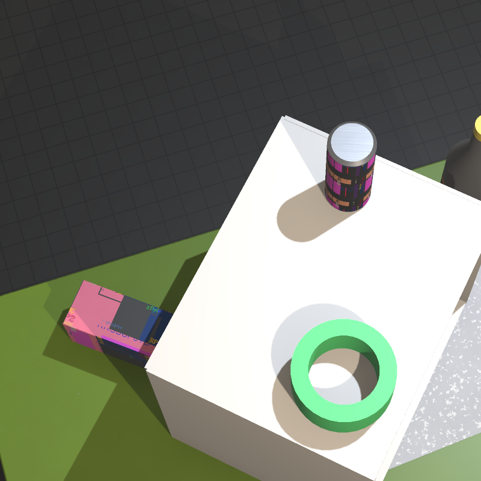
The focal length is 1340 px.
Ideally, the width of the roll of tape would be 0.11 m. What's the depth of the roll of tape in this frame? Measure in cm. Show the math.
True size ~ 11.2 cm
Endpoints: (290, 375), (397, 375)
Size in pixels = 397 - 290 = 107 px
Depth = focal length * true size / size in pixels = 1340 * 11.2 / 107 = 140.3 cm
